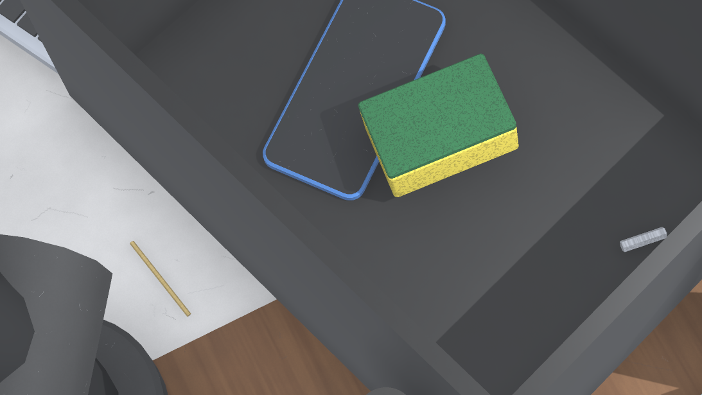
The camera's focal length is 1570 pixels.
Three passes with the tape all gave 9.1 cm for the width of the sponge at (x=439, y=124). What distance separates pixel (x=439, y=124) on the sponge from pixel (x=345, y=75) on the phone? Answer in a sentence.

The Euclidean distance from pixel (x=439, y=124) on the sponge to pixel (x=345, y=75) on the phone measures 9.6 cm.

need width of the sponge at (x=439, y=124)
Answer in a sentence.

The true width of the sponge at (x=439, y=124) is 9.1 cm.

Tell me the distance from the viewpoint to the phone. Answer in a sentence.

The phone has a depth from the camera of 108.6 cm.

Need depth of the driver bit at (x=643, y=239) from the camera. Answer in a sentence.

Relative to the camera, the driver bit at (x=643, y=239) sits at a depth of 104.3 cm.

